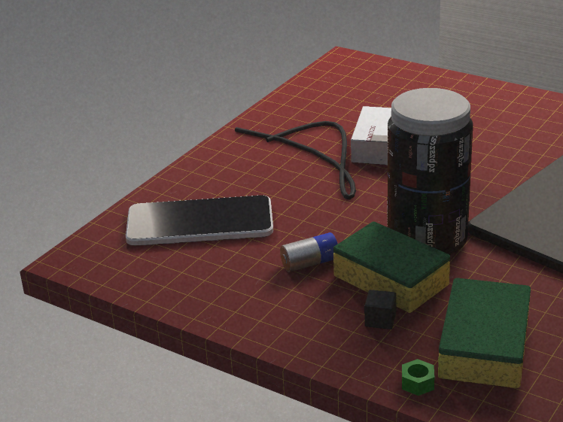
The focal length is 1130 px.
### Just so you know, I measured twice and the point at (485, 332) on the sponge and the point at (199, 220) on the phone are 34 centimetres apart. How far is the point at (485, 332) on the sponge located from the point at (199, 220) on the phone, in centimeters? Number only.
34

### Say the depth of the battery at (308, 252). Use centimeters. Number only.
105.8

